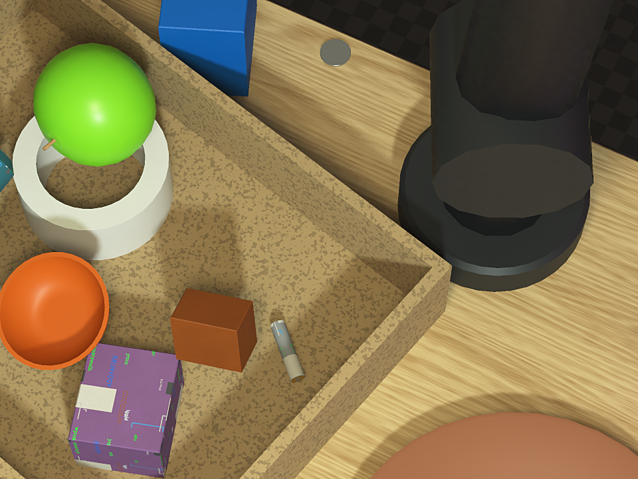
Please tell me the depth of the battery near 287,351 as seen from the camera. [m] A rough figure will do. ~1.3 m
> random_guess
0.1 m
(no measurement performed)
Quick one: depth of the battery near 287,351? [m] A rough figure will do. ~1.3 m
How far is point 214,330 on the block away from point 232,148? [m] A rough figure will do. ~0.2 m
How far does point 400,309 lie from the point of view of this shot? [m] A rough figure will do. ~1.3 m
